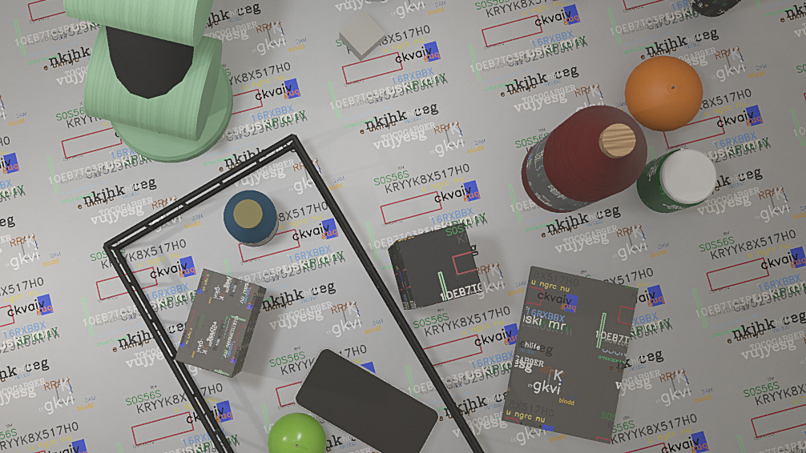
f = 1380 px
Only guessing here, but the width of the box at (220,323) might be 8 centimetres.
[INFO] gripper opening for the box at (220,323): 7 centimetres
